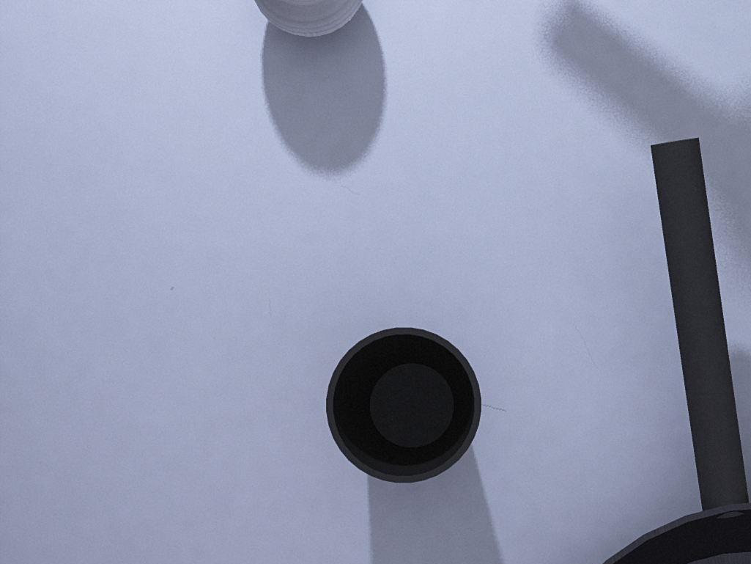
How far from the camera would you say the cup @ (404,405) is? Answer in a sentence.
The cup @ (404,405) sits about 26.2 inches away.
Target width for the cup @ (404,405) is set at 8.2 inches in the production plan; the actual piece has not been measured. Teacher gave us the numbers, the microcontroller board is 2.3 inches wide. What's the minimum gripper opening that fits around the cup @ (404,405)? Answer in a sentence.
I'd say 2.6 inches.
